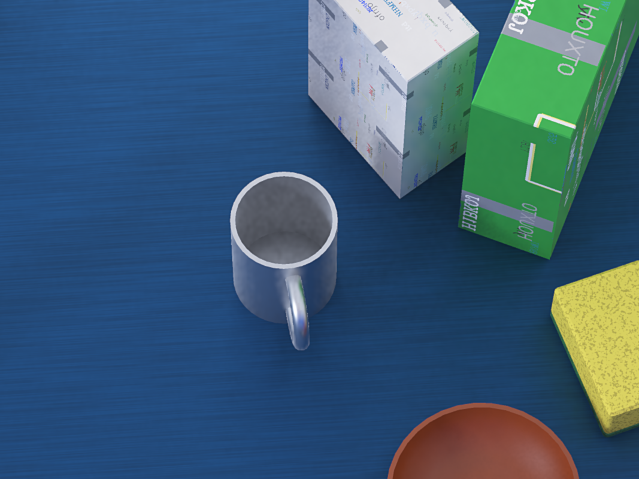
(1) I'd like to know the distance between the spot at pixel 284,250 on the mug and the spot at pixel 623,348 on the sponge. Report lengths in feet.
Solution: 0.8 ft
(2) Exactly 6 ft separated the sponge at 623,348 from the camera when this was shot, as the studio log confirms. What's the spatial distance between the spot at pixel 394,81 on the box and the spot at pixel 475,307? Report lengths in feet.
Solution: 0.6 ft
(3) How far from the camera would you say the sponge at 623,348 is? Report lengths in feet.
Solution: 6 ft
